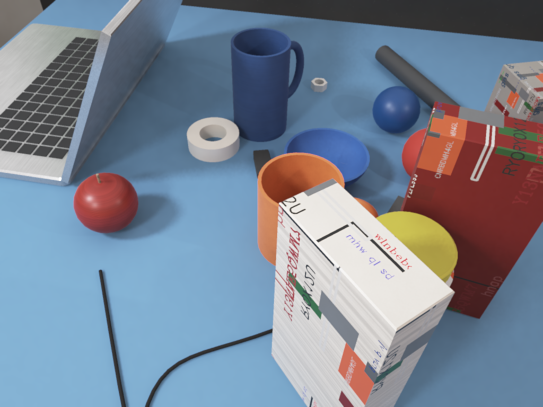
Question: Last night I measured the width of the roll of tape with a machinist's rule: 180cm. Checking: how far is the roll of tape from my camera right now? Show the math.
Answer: 180cm can't be right, so I'll go by the picture.
Real span ≈ 5.8 cm
Edges: (188, 140), (238, 138)
Span in pixels = √((238 - 188)² + (140 - 138)²) = 50 px
Focal length ≈ 480 px
Depth = focal length × real span / span in pixels = 480 × 5.8 / 50 = 55.7 cm
